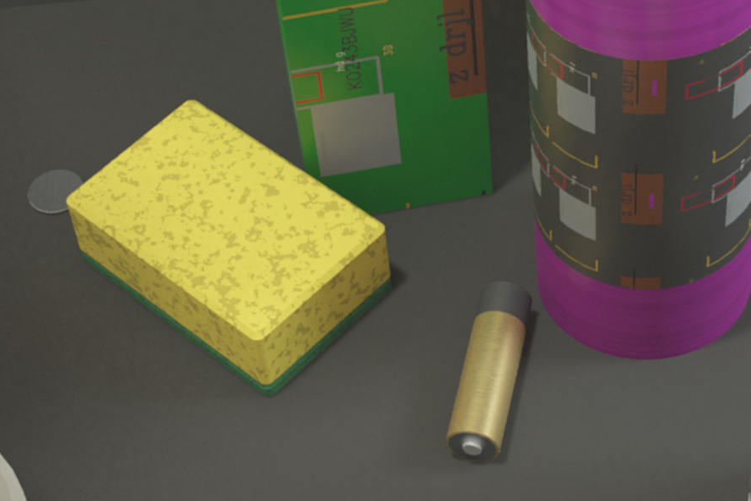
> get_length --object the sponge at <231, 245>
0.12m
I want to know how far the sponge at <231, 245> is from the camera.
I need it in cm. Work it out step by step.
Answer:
Real span = 12.0 cm (as stated)
Opposite edges: (117, 156), (347, 327)
Span in pixels = √((347 − 117)² + (327 − 156)²) = 287 px
Focal length ≈ 2140 px
Distance = focal length × real span ÷ span in pixels = 2140 × 12.0 ÷ 287 = 89.5 cm
